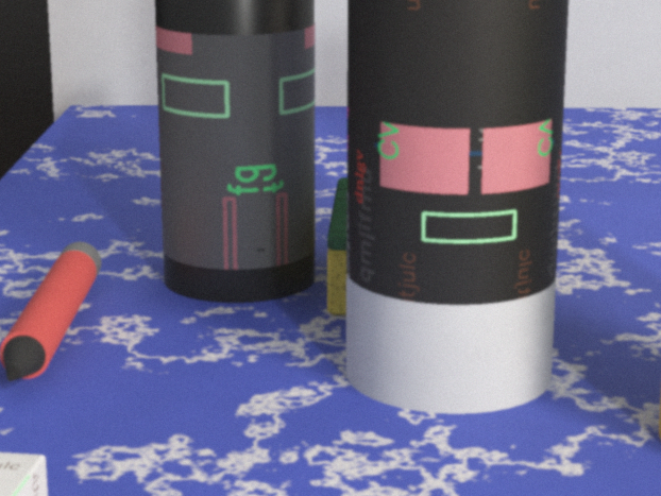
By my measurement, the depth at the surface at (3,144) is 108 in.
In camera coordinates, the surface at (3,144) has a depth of 108 in.
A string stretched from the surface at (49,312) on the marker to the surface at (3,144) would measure 93.2 in.
